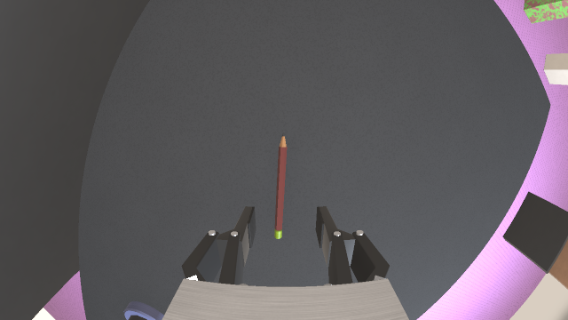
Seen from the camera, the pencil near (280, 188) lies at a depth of 19 cm.
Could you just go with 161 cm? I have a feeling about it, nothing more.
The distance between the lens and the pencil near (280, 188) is 19 cm.
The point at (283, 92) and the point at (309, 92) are 2 cm apart.
